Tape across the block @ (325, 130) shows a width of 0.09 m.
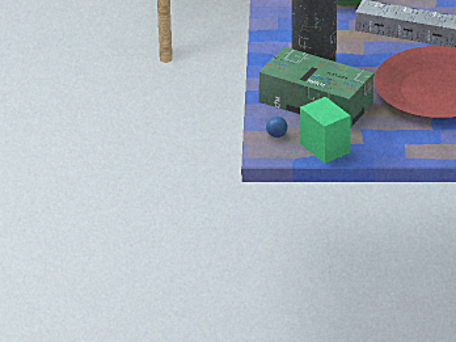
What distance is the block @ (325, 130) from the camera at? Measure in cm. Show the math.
Physical size = 9.0 cm (your figure)
Edge pixels: (300, 130), (349, 130)
Size in pixels = 349 - 300 = 49 px
Focal length ~ 2380 px
Depth = focal length * physical size / size in pixels = 2380 * 9.0 / 49 = 437.1 cm
